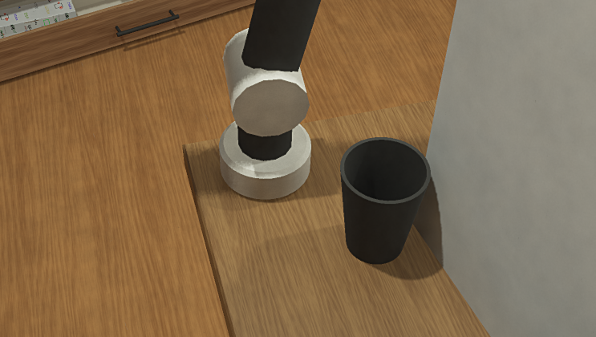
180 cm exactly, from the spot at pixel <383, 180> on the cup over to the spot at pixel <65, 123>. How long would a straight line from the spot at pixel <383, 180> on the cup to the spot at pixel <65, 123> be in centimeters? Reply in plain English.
180 cm

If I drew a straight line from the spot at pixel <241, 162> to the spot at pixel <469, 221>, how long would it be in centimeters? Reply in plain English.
Straight line: 26 cm.

